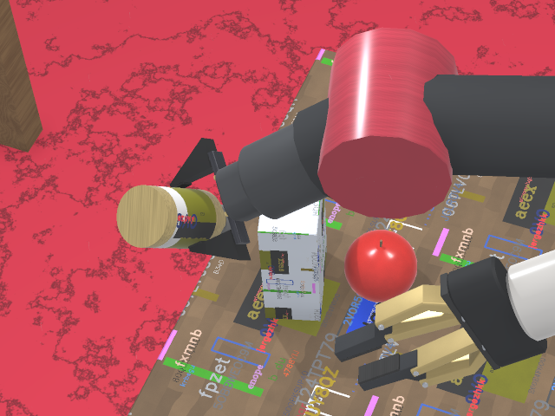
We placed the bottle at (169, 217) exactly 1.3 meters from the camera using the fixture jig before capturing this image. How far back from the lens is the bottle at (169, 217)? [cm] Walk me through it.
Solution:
Distance = 130.0 cm (given)
There's nothing to calculate: the depth is 130.0 cm.
